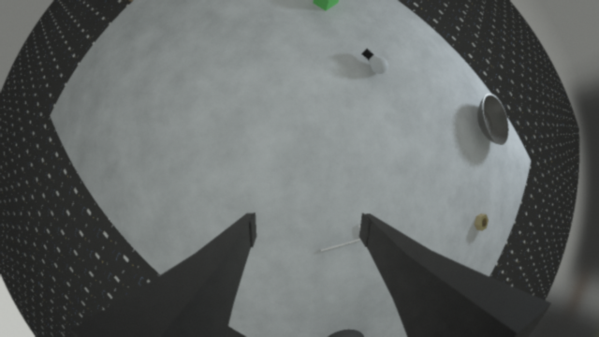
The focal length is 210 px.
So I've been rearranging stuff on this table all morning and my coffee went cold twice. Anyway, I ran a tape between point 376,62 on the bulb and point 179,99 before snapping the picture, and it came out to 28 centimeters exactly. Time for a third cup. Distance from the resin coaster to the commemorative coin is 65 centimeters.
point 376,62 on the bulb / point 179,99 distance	28 centimeters
